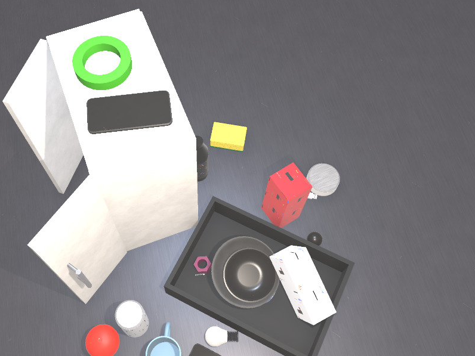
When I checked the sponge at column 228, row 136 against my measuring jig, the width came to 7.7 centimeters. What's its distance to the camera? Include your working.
True span = 7.7 cm (as stated)
Edges: (211, 134), (244, 139)
Span in pixels = sqrt((244 - 211)^2 + (139 - 134)^2) = 33 px
Focal length ≈ 540 px
Distance from the camera = focal length * true span / span in pixels = 540 * 7.7 / 33 = 126.0 cm
